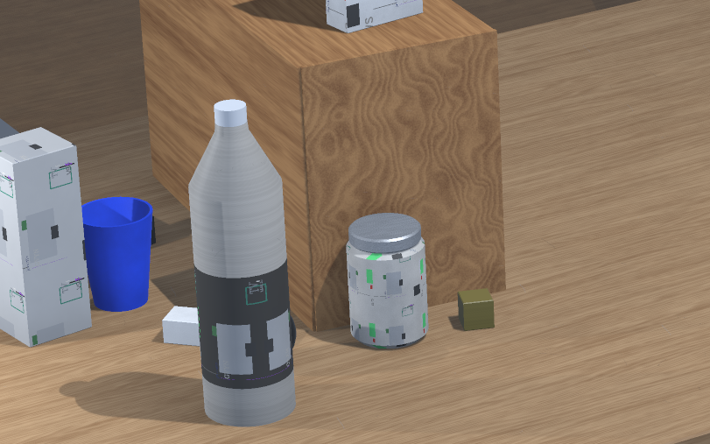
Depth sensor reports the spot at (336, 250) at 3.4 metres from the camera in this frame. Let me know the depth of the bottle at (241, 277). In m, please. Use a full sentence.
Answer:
Measured from the camera, the bottle at (241, 277) is 3.2 metres away.
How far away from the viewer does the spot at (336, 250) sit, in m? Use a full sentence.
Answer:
The range from the camera to the spot at (336, 250) is 3.4 metres.
